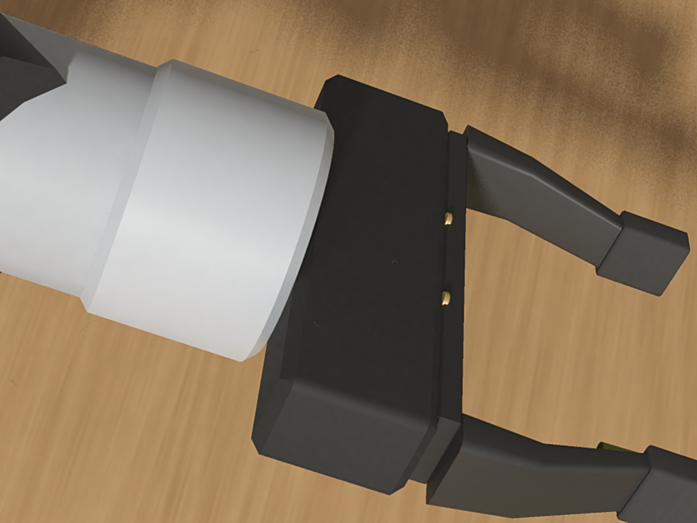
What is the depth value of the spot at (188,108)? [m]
0.386
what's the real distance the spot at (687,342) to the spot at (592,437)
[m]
0.056
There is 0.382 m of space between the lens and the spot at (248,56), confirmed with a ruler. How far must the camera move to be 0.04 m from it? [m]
0.342
